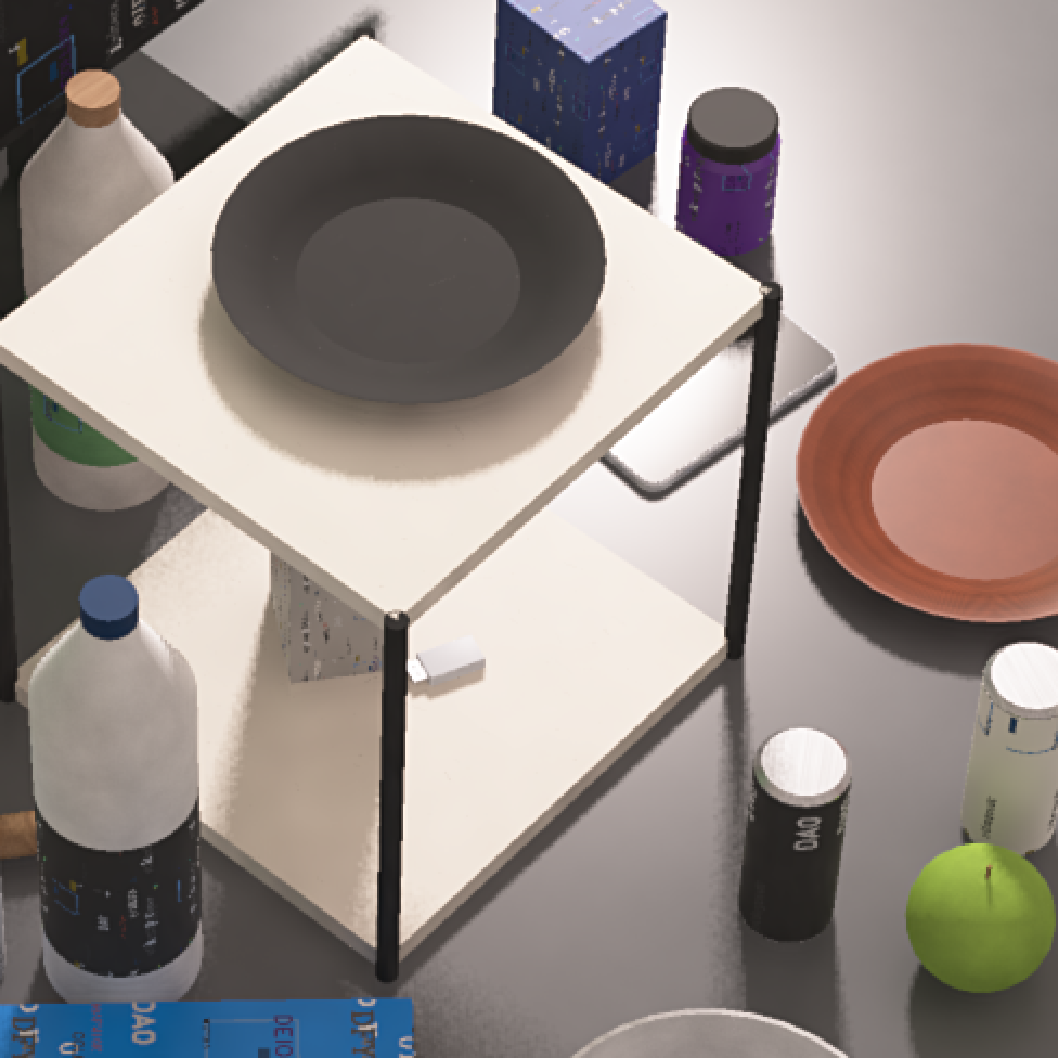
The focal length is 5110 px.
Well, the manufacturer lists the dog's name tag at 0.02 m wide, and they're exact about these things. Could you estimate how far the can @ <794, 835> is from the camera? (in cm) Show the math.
True size ≈ 5.2 cm
Edges: (746, 830), (843, 841)
Size in the image = √((843 − 746)² + (841 − 830)²) = 98 px
Distance from the camera = focal length × true size ÷ size in the image = 5110 × 5.2 ÷ 98 = 271.1 cm
